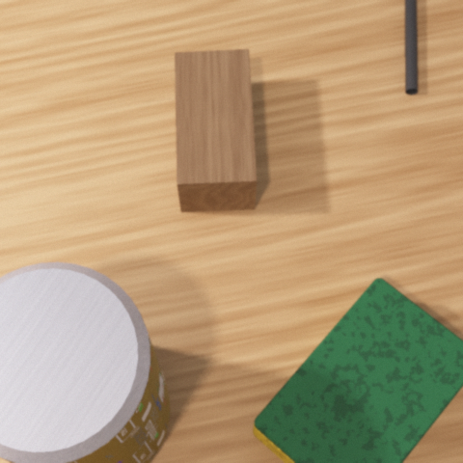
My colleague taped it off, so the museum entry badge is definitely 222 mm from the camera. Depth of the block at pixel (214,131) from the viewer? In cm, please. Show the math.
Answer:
Actual span ≈ 3.8 cm
Edges: (175, 132), (253, 129)
Span in the image = √((253 − 175)² + (132 − 129)²) = 78 px
Focal length ≈ 830 px
Distance = focal length × actual span / span in the image = 830 × 3.8 / 78 = 40.4 cm
